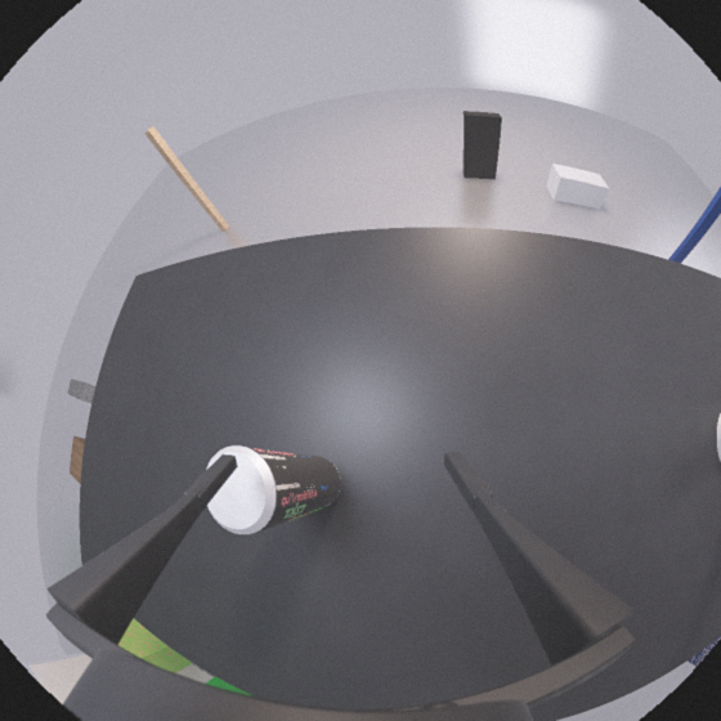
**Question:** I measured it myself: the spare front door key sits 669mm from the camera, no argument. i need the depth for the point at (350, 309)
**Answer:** It's 318mm away.

